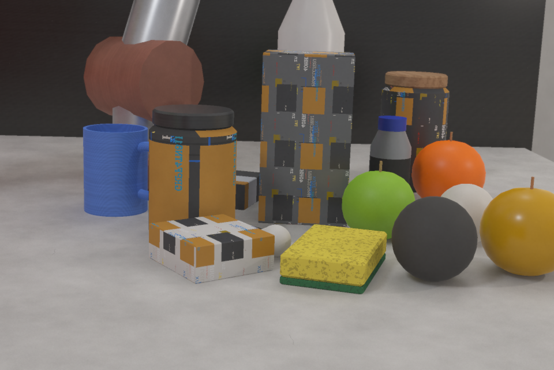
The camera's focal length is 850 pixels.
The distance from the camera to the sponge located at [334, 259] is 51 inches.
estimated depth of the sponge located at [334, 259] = 51 inches
